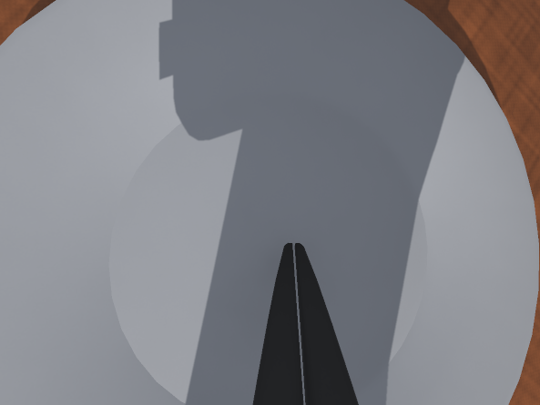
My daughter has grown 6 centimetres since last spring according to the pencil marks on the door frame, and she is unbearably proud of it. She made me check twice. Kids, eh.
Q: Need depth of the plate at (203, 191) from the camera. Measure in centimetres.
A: 12
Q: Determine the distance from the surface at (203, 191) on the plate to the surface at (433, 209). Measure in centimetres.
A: 11
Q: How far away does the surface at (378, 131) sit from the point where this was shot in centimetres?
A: 14
